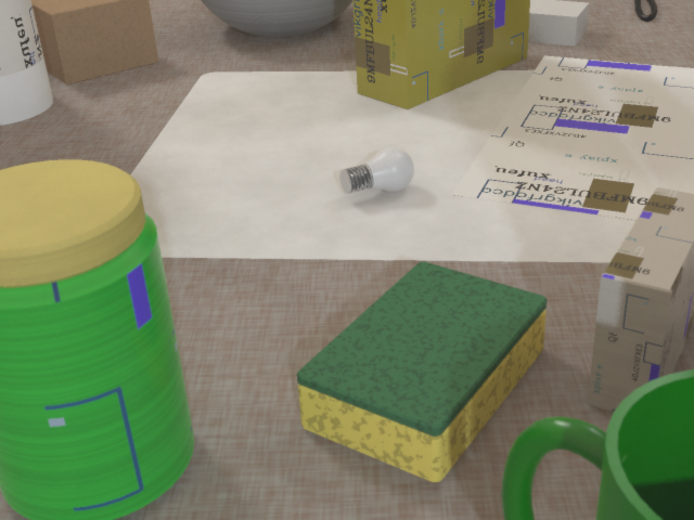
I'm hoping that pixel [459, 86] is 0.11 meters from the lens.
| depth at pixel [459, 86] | 0.79 meters |
